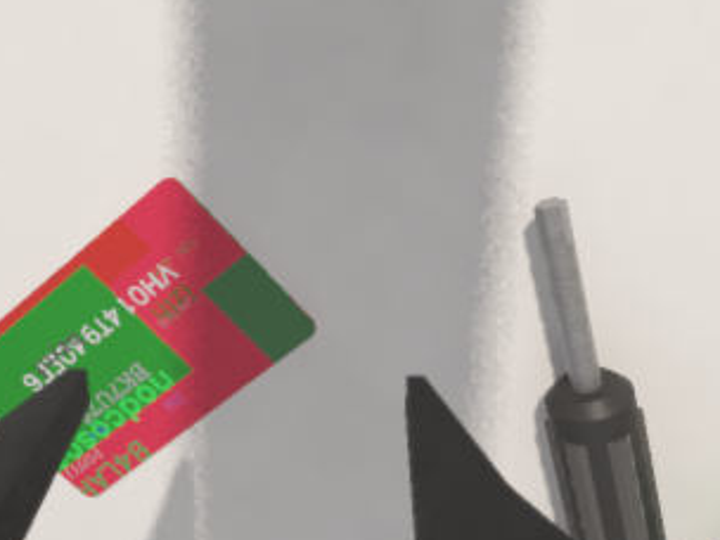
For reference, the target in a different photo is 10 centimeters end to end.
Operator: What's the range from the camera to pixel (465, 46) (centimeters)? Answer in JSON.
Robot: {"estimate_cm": 19.8}
